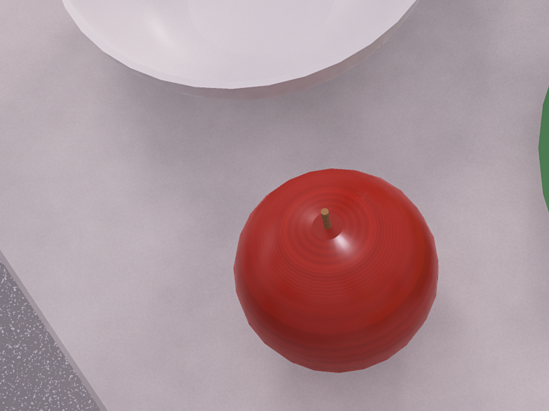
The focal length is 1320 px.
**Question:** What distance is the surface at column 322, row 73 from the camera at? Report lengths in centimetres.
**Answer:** 49.5 centimeters

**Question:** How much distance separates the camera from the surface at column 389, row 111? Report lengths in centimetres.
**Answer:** 53.7 centimeters

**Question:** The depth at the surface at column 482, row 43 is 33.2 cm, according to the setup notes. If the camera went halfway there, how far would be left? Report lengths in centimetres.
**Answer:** 16.6 centimeters

